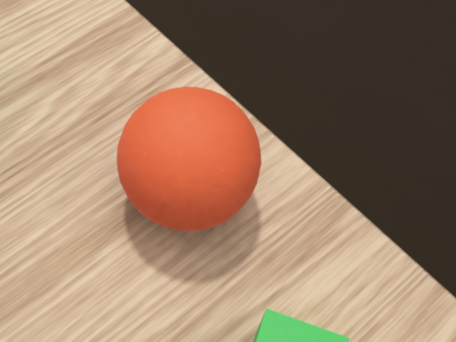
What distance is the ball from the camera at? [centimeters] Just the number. 23.6
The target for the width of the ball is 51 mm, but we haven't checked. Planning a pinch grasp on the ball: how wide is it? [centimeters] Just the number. 5.4
